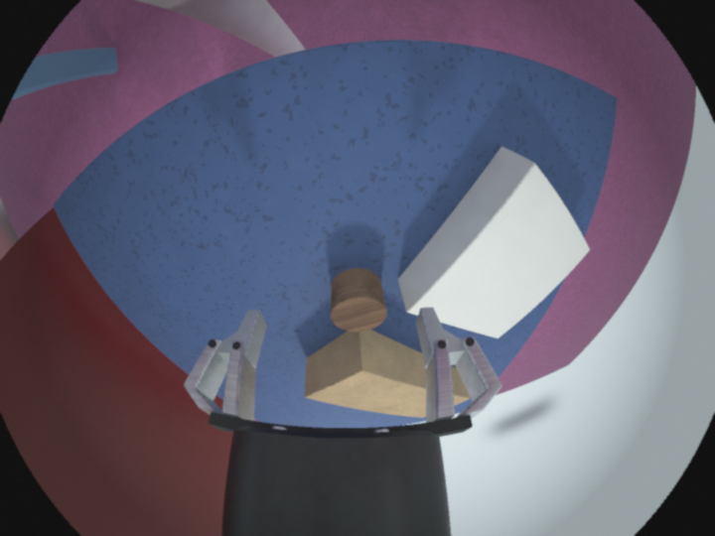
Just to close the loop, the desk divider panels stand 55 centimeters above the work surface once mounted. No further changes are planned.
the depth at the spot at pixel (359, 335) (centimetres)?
22.6 centimeters, roughly.
